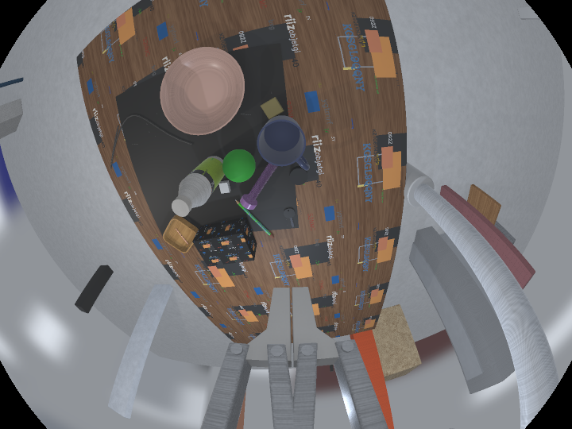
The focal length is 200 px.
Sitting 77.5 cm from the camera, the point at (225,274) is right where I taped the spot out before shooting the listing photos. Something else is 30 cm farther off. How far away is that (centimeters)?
It works out to 107.5 cm.

